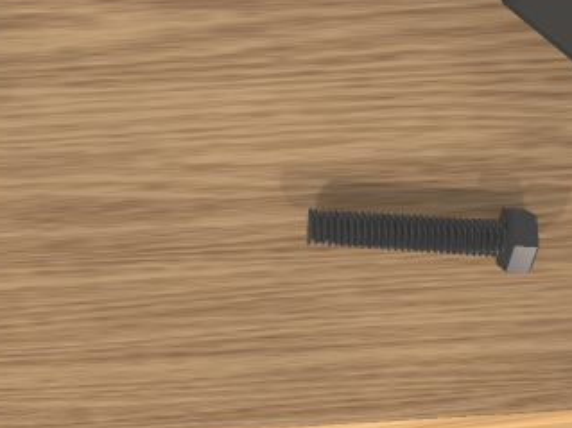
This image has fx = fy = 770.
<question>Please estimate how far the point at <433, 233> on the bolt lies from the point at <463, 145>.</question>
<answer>approximately 2.8 cm</answer>
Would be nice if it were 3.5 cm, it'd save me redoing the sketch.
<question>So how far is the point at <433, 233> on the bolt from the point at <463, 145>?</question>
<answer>approximately 2.8 cm</answer>
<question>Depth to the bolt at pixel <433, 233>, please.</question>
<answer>approximately 23.3 cm</answer>
